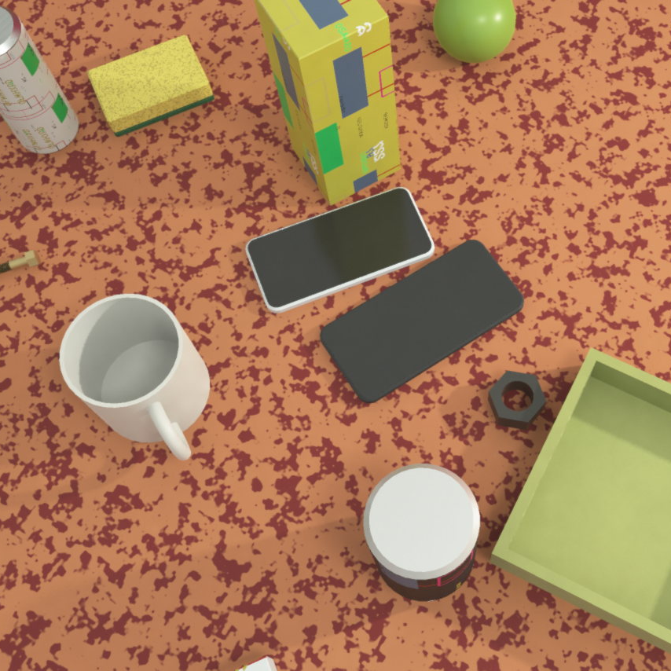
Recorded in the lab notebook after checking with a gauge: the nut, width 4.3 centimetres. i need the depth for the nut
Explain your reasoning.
Physical size = 4.3 cm (your figure)
Opposite edges: (489, 395), (544, 405)
Apparent size = sqrt((544 - 489)**2 + (405 - 395)**2) = 56 px
Focal length ~ 970 px
Depth = focal length * physical size / apparent size = 970 * 4.3 / 56 = 74.5 cm
